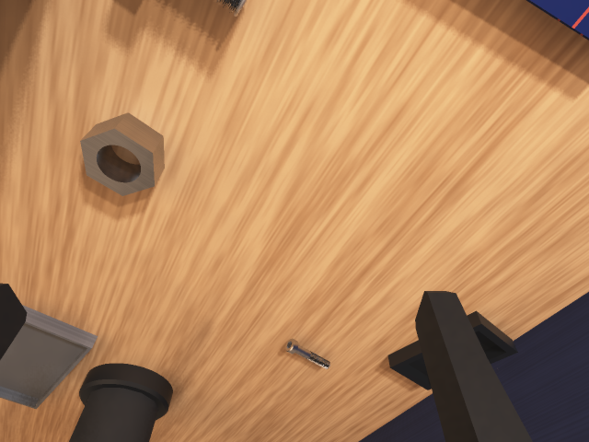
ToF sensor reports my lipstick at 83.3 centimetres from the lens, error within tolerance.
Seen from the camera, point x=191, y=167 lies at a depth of 24.3 centimetres.
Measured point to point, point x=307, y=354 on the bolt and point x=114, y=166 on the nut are 22.8 centimetres apart.
